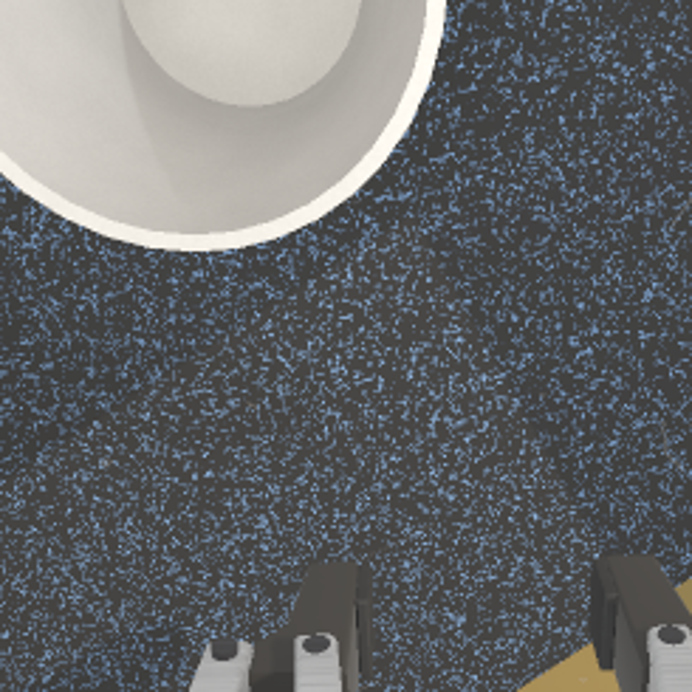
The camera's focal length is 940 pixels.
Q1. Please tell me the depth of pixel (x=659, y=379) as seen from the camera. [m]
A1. 0.257 m

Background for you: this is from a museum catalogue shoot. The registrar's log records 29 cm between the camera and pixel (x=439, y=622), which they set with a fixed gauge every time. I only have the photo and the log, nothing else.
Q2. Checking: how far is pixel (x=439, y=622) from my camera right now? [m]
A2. 0.29 m

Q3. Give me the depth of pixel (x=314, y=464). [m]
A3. 0.273 m

